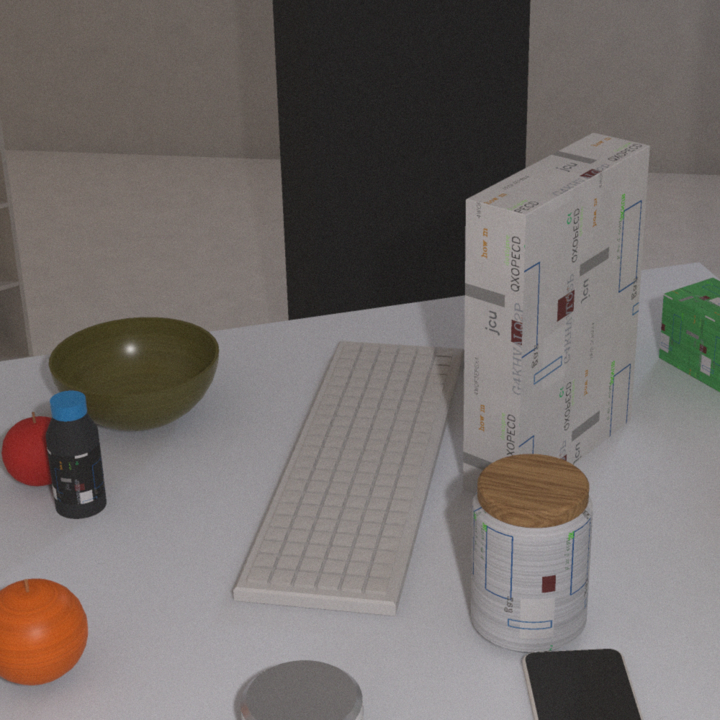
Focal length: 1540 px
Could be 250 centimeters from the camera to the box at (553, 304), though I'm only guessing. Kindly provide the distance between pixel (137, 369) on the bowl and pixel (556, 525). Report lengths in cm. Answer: 57.6 centimeters.
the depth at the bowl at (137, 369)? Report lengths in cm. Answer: 153.5 centimeters.
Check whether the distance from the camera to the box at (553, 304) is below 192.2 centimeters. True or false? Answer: True.
